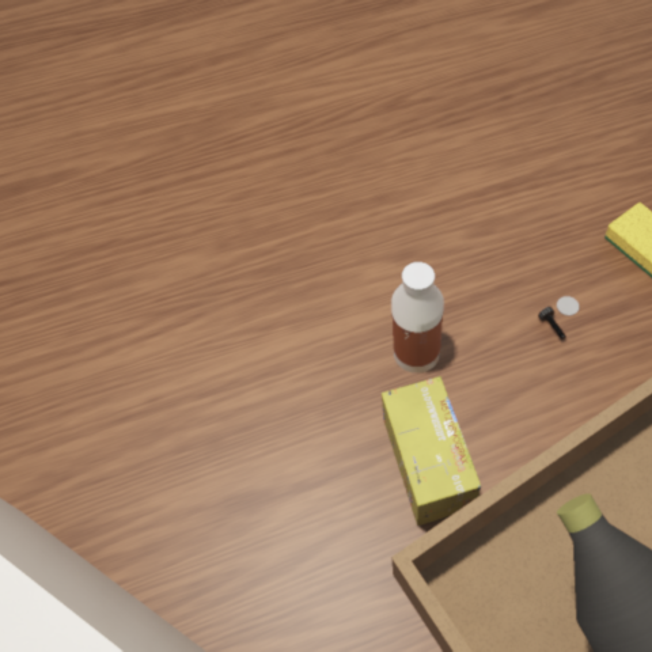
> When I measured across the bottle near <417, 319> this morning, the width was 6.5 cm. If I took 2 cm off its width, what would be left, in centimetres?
4.5 cm
